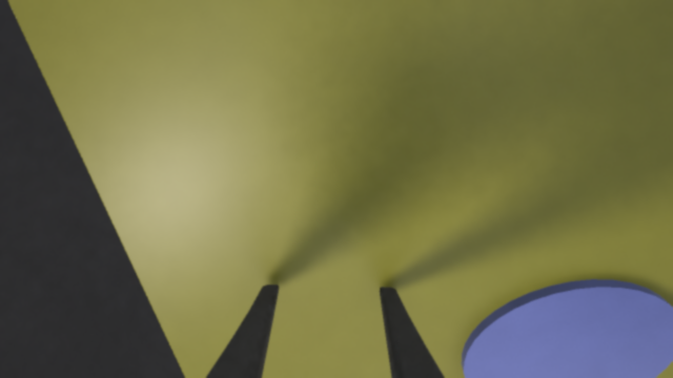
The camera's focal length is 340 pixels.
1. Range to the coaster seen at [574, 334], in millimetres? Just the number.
144
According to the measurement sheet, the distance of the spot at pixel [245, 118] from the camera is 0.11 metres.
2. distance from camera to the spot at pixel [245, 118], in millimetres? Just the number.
110
